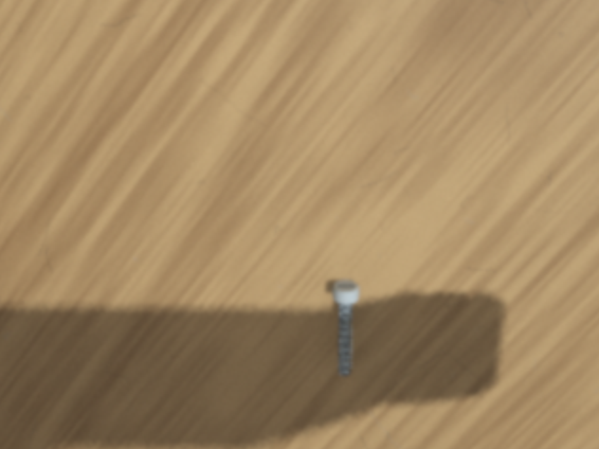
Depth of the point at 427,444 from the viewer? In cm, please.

About 22.5cm.

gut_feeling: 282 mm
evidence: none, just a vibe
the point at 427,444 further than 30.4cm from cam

No

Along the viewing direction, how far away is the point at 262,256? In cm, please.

About 20.1cm.

